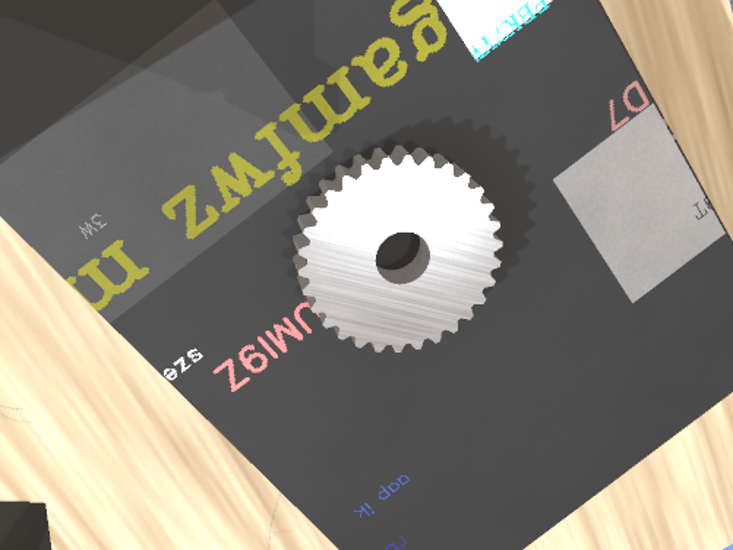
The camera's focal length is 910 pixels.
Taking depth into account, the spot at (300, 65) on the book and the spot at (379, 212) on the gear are 0.039m apart.
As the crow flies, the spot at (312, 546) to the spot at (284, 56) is 0.161m.
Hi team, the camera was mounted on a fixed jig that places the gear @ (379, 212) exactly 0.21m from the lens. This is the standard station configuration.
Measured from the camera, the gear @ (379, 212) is 0.21m away.
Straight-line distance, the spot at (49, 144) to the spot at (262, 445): 0.092m.
